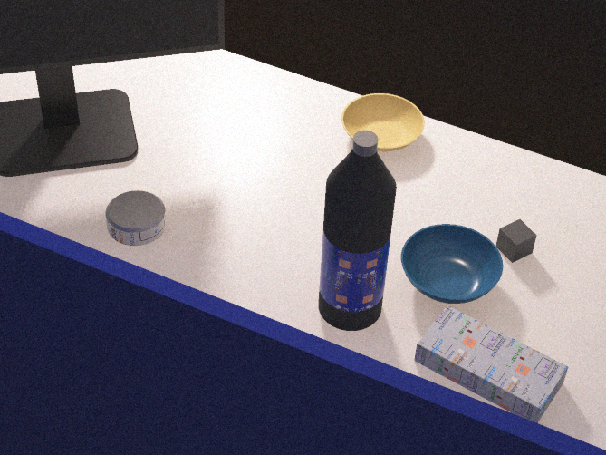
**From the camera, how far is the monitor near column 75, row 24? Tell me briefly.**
1.74 metres, roughly.

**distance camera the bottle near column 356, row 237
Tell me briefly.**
Close to 1.5 metres.

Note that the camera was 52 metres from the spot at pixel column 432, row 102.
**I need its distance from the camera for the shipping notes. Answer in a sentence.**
I think there's been a mix-up: it looks like 2.38 metres, not 52 metres.

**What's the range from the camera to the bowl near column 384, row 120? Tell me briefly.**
Around 1.93 metres.

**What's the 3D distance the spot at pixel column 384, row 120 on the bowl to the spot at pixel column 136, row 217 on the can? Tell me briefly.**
Straight line: 0.45 metres.

